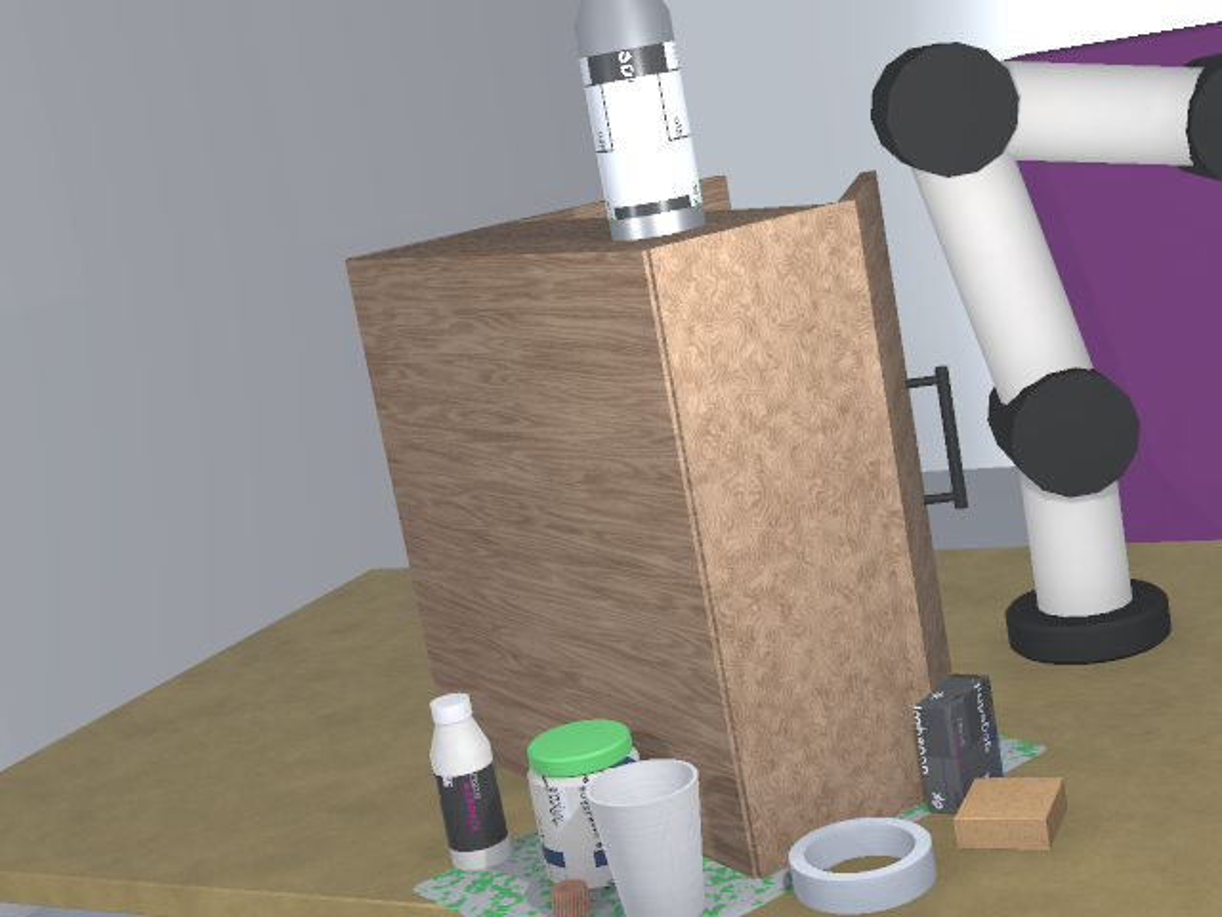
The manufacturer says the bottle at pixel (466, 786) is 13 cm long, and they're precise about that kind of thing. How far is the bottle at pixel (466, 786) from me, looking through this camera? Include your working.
Physical size = 13.0 cm, as given
Edge pixels: (448, 696), (484, 868)
Size in pixels = √((484 - 448)² + (868 - 696)²) = 176 px
Focal length ≈ 1860 px
Distance from the camera = focal length · physical size / size in pixels = 1860 · 13.0 / 176 = 137.4 cm
